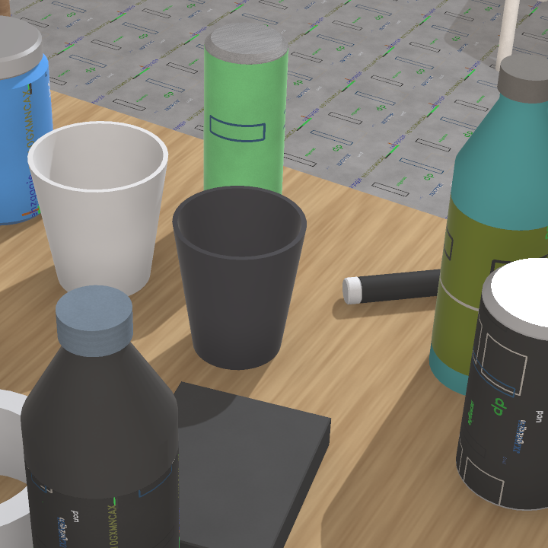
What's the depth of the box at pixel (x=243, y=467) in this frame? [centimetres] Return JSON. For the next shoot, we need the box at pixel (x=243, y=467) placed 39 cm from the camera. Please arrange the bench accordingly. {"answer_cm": 68.6}
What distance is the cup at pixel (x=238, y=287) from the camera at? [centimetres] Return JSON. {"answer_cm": 73.7}
